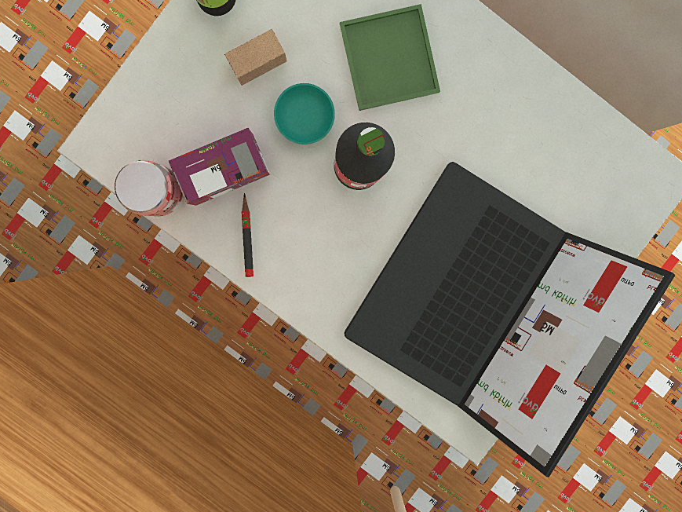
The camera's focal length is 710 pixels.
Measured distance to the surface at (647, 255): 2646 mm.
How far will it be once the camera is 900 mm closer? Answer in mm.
1746 mm
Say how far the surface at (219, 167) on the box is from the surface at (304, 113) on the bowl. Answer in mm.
220 mm
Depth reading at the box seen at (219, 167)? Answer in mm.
1350 mm
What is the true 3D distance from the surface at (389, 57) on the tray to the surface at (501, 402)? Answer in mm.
725 mm
